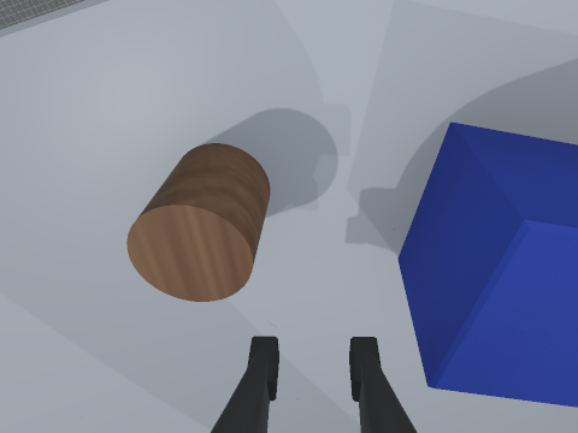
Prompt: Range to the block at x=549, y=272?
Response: 83 millimetres

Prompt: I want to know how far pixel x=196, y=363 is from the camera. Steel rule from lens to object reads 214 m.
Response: That 214 m doesn't fit this picture. I'd estimate 214 millimetres.

